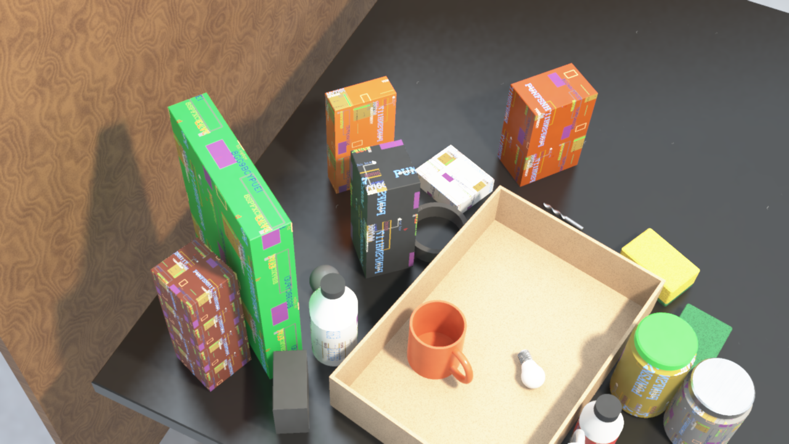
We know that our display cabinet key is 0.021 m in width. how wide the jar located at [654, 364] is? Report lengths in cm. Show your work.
Depth ≈ 113.2 cm
Opposite edges: (623, 350), (683, 380)
Size in pixels = sqrt((683 - 623)^2 + (380 - 350)^2) = 67 px
Focal length ≈ 950 px
Actual size = depth * size in pixels / focal length = 113.2 * 67 / 950 = 8.0 cm
